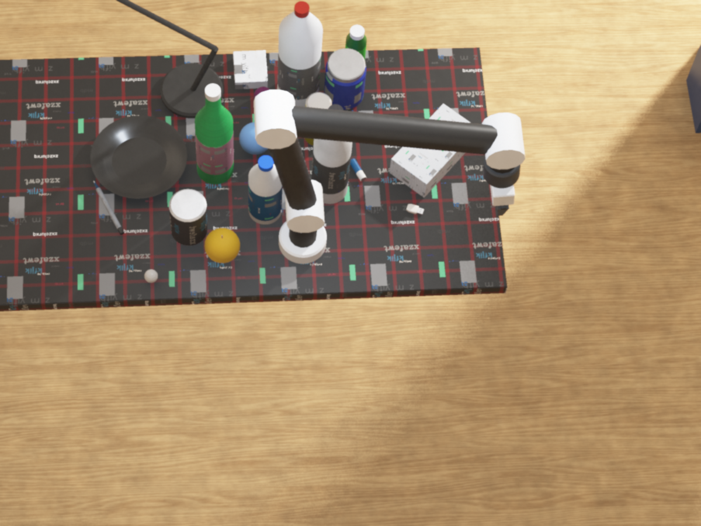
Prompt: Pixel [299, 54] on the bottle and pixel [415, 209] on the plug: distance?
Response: 40 centimeters

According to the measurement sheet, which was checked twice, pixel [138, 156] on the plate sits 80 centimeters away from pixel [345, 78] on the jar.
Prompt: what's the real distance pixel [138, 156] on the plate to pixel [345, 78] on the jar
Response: 80 centimeters

